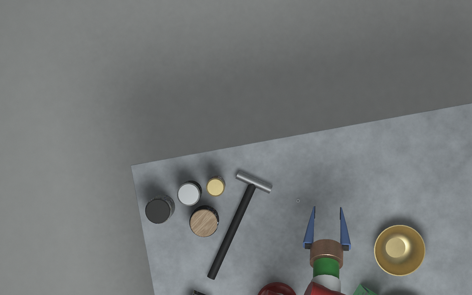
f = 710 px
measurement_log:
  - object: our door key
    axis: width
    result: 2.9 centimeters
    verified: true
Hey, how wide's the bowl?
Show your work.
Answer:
Depth ~ 209.6 cm
Opposite edges: (374, 250), (425, 250)
Size in the image = 425 - 374 = 51 px
True size = depth * size in the image / focal length = 209.6 * 51 / 710 = 15.1 cm
